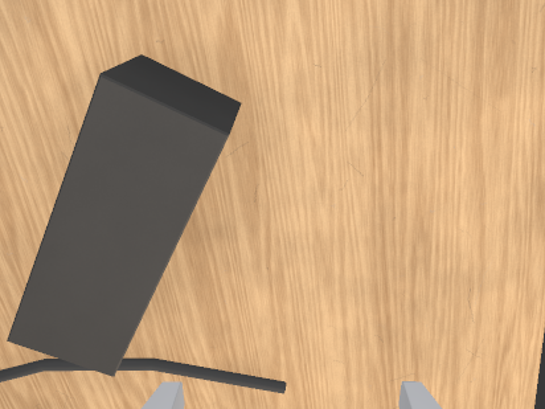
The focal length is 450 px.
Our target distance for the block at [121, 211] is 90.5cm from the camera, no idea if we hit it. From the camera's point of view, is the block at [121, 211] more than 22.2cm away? no
